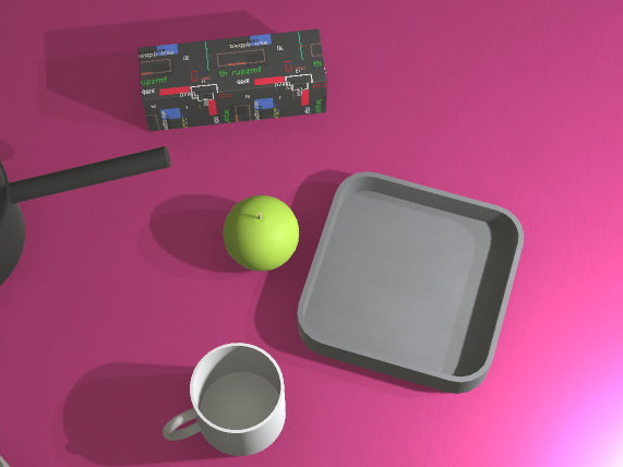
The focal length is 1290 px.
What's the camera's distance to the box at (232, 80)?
Its depth is about 1.4 m.

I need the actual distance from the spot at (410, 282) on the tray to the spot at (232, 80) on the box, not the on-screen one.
I get 0.29 m.

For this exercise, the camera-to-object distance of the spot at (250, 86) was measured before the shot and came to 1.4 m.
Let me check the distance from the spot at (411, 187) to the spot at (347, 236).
I get 0.09 m.

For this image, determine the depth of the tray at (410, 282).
That's 1.38 m.

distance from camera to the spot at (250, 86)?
Using the given value, 1.4 m.

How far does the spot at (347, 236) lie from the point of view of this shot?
It's 1.4 m away.

